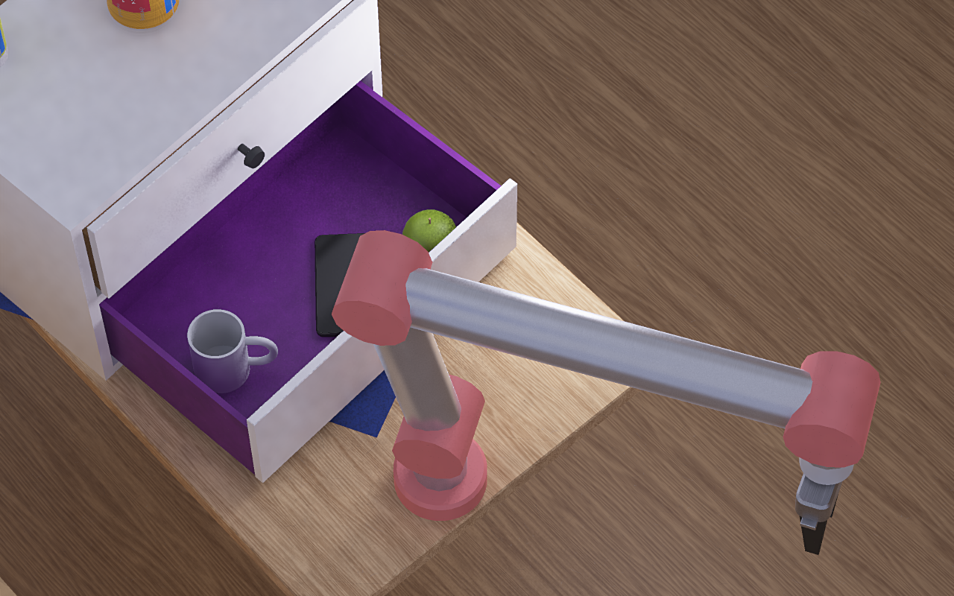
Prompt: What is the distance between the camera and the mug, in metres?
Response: The mug is at a depth of 3.29m.

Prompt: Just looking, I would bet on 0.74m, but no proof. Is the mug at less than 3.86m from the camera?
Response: Yep.

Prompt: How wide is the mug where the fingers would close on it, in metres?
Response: The span of the mug from edge to edge is 0.09m.

